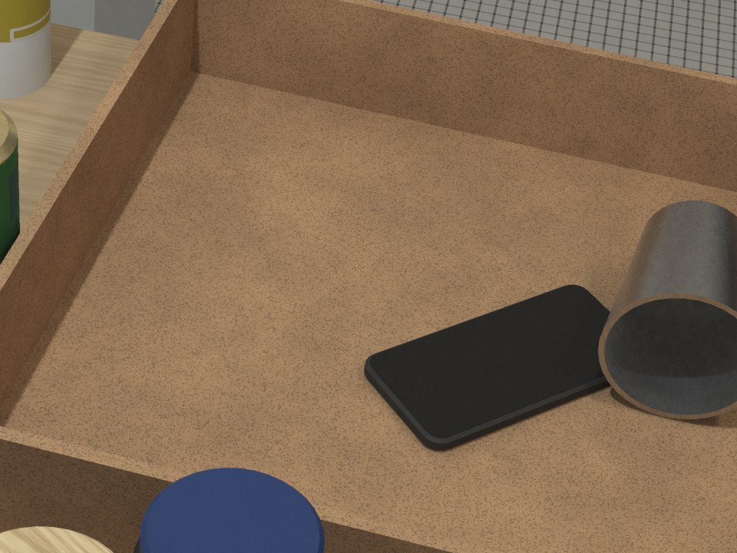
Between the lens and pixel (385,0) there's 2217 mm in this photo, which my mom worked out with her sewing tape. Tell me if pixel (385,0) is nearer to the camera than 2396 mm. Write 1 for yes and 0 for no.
1
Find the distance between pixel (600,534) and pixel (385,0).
~1587 mm
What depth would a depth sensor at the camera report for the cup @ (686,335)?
~782 mm
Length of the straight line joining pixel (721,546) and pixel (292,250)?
~242 mm
